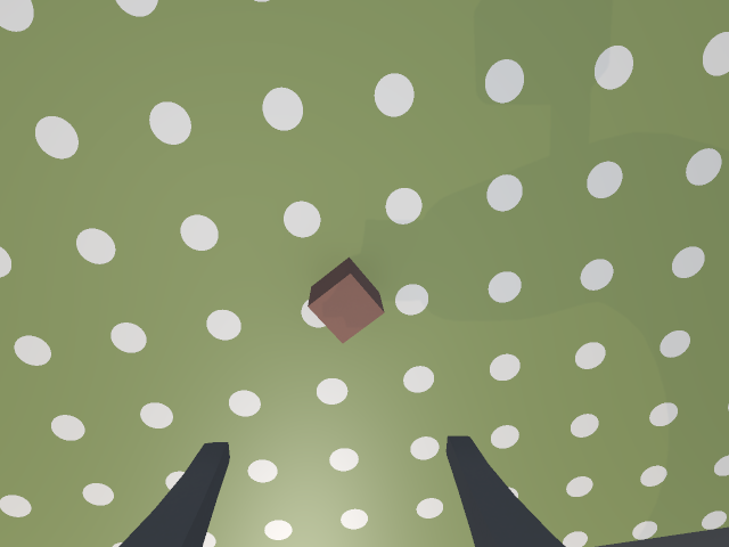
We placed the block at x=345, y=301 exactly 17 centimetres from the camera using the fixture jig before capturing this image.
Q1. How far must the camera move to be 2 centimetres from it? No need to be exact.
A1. 15 centimetres

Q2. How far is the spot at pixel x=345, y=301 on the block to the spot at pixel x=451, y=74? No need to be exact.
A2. 10 centimetres

